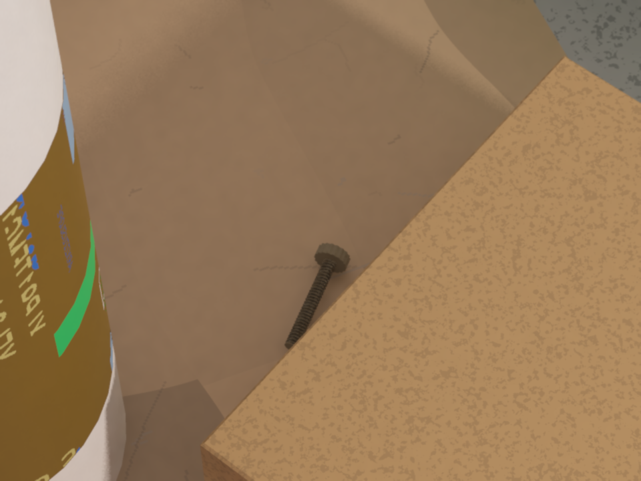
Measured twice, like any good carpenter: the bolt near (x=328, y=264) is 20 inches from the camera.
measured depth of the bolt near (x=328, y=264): 20 inches
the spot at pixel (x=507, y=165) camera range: 19 inches
